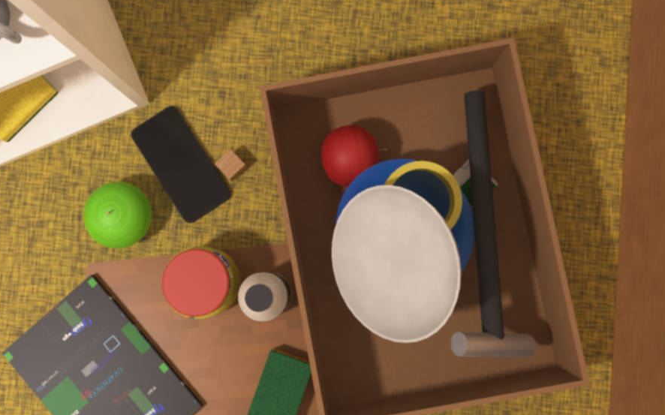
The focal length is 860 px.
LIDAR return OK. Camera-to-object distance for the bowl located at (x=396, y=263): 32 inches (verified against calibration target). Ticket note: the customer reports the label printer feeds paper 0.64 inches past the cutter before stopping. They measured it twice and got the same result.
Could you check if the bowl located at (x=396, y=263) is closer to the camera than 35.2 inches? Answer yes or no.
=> yes
